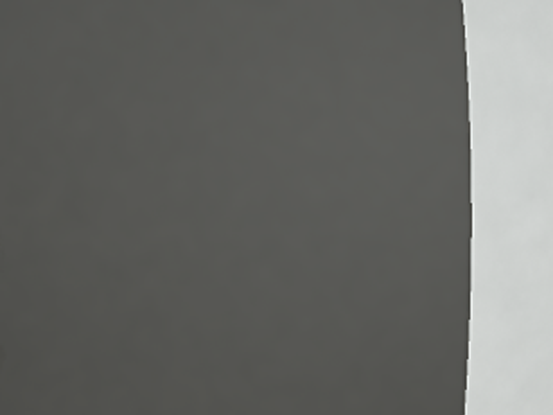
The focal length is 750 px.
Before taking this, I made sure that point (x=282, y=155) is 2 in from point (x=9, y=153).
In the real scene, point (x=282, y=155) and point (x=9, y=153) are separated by 2 in, point to point.
